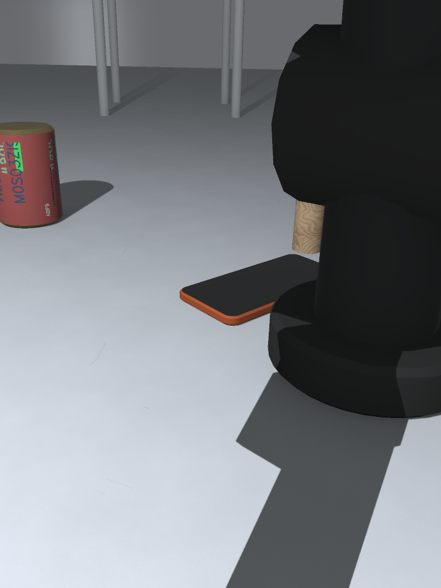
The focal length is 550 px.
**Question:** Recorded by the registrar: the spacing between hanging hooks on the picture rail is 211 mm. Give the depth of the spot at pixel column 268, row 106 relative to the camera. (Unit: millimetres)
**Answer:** 1901 mm

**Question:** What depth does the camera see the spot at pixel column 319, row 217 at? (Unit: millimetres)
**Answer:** 561 mm

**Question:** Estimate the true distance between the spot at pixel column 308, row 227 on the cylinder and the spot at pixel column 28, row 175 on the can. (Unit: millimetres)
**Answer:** 311 mm

